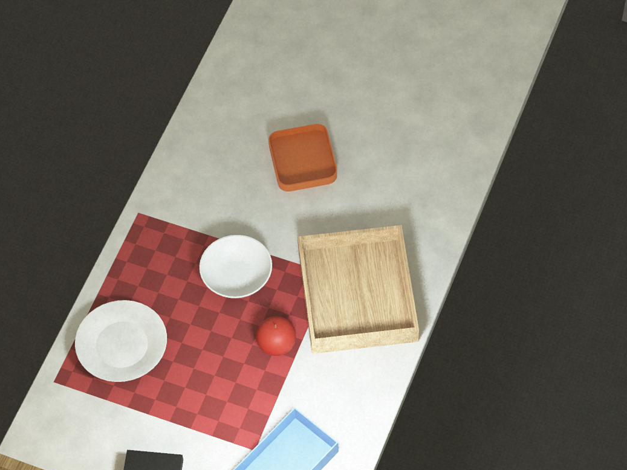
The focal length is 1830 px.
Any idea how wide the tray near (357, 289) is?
22 cm
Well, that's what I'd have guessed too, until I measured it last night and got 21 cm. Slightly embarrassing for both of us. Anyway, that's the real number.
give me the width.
21 cm
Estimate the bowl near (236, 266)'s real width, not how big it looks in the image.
14 cm
